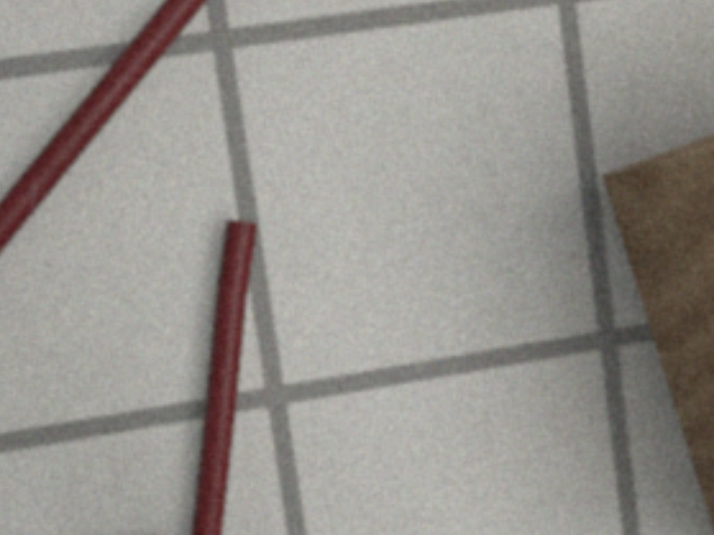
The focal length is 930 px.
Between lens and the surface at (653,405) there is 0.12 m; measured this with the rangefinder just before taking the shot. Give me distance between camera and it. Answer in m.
0.12 m.
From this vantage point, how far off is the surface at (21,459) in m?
0.1 m.
